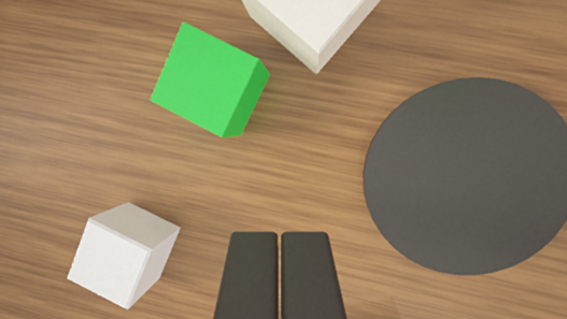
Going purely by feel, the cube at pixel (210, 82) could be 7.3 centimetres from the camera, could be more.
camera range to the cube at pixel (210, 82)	12.5 centimetres
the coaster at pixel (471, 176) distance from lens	15.1 centimetres
